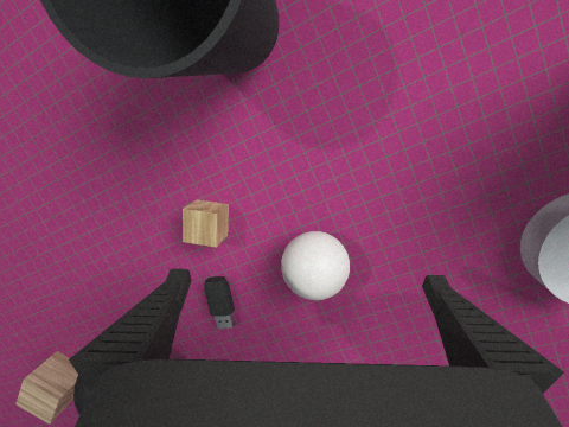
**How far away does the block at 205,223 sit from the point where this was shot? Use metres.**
0.195

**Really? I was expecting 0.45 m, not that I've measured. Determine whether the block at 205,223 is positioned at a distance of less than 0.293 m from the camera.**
yep

